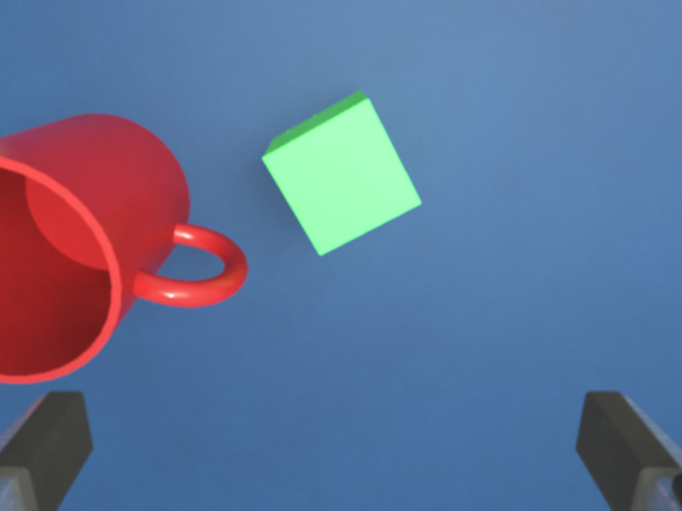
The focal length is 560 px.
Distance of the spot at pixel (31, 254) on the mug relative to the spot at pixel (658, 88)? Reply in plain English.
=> About 303 mm.
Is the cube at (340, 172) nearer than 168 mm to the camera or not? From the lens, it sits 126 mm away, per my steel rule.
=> Yes.
